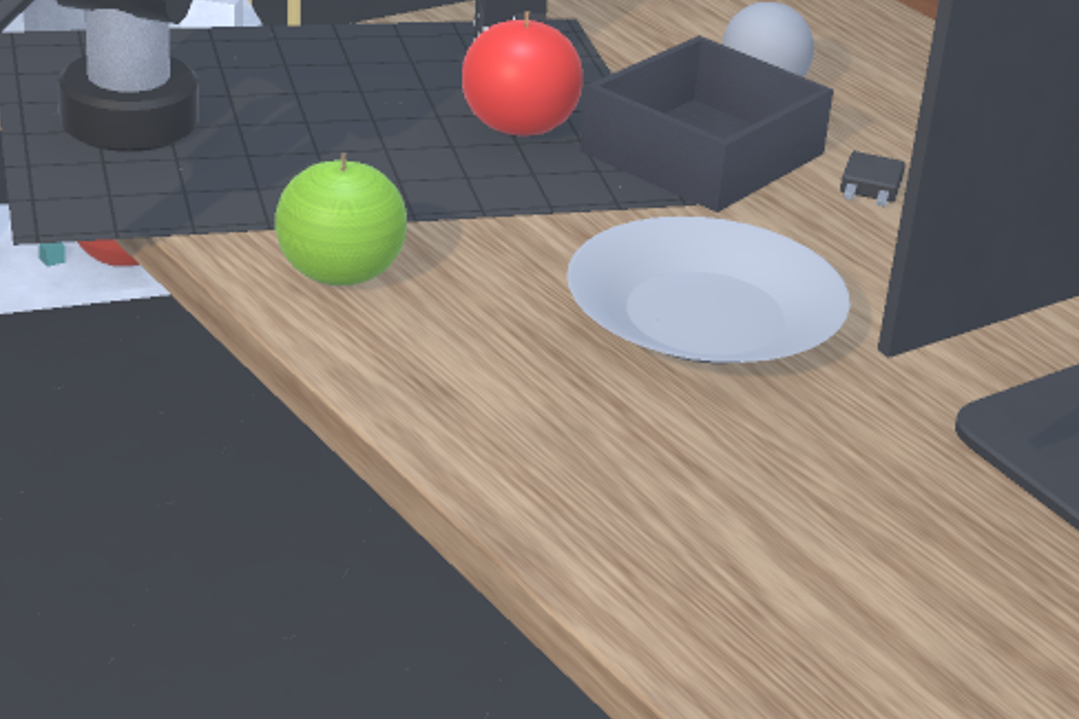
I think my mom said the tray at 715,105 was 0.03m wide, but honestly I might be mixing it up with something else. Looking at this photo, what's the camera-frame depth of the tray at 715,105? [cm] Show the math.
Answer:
Physical size ≈ 14.9 cm
Opposite edges: (600, 80), (805, 163)
Size in the image = sqrt((805 - 600)^2 + (163 - 80)^2) = 221 px
Focal length ≈ 2120 px
Depth = focal length * physical size / size in the image = 2120 * 14.9 / 221 = 142.9 cm
